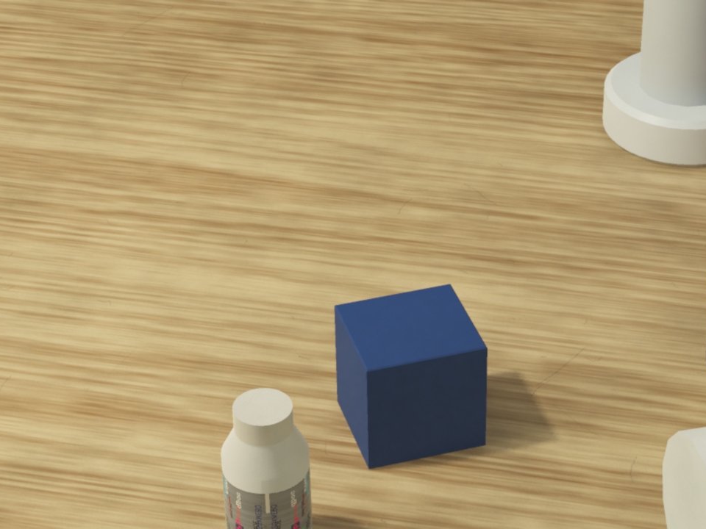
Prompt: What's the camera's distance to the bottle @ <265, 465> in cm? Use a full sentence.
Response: The z-distance from the camera to the bottle @ <265, 465> is 105.3 cm.

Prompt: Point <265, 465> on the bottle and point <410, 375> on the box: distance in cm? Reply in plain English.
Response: Straight-line distance, point <265, 465> on the bottle to point <410, 375> on the box: 11.3 cm.

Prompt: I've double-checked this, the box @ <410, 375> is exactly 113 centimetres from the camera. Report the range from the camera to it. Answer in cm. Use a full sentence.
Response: Relative to the camera, the box @ <410, 375> sits at a depth of 113 cm.

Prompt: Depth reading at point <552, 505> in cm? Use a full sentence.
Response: The camera depth at point <552, 505> is 113.2 cm.

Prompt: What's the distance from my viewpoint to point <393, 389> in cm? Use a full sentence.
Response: Relative to the camera, point <393, 389> sits at a depth of 113.2 cm.

